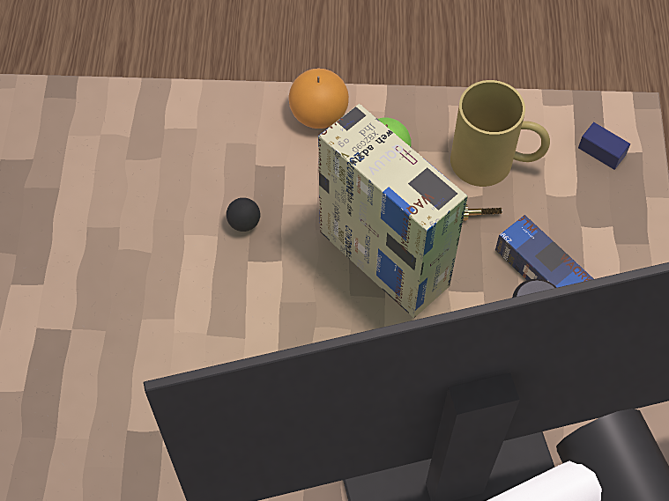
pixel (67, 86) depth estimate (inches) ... 58.2
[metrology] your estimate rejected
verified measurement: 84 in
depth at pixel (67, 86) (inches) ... 84
